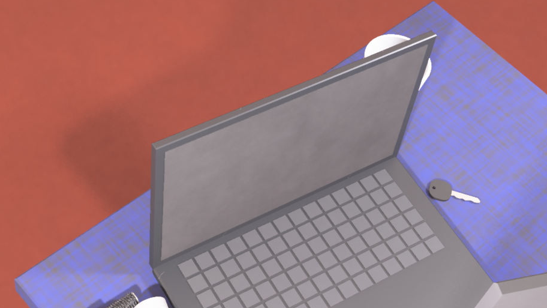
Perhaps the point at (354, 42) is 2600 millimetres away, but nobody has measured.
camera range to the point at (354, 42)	2061 millimetres
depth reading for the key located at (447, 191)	1084 millimetres
